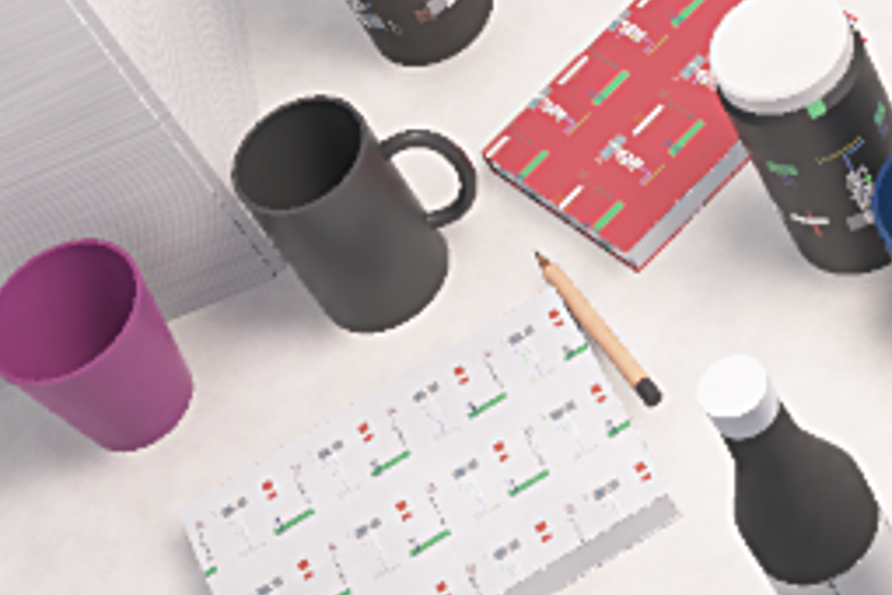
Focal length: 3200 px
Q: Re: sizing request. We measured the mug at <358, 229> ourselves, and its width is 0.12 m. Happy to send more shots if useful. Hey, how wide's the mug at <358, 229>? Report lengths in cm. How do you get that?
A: Real span = 12.0 cm, as given
So the width is 12.0 cm.
